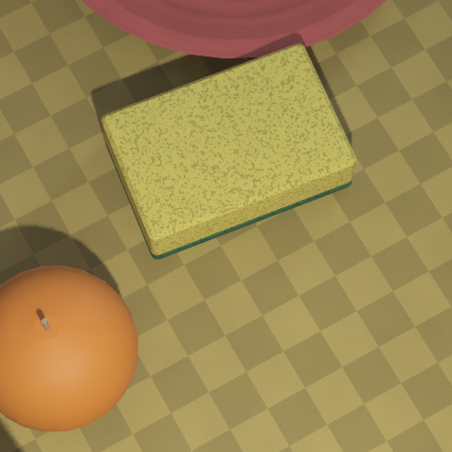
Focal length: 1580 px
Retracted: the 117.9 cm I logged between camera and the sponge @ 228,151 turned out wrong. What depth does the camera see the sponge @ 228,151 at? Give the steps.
Physical size ~ 7.3 cm
Endpoints: (203, 78), (257, 221)
Size in pixels = sqrt((257 - 203)**2 + (221 - 78)**2) = 153 px
Distance = focal length * physical size / size in pixels = 1580 * 7.3 / 153 = 75.4 cm
